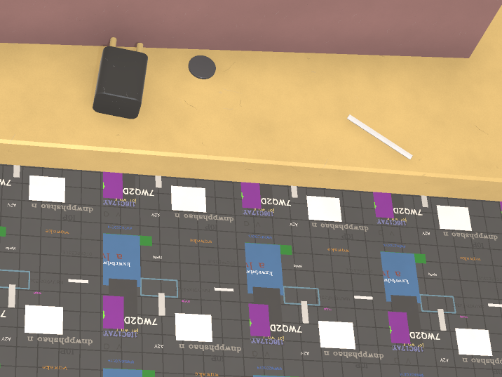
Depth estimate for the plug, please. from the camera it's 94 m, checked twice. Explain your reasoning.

94 m can't be right, so I'll go by the picture.
Actual size: about 4.7 cm
Opposite edges: (115, 115), (126, 49)
Size in the image = sqrt((126 - 115)^2 + (115 - 49)^2) = 67 px
Focal length: about 1370 px
Depth = focal length * actual size / size in the image = 1370 * 4.7 / 67 = 96.1 cm
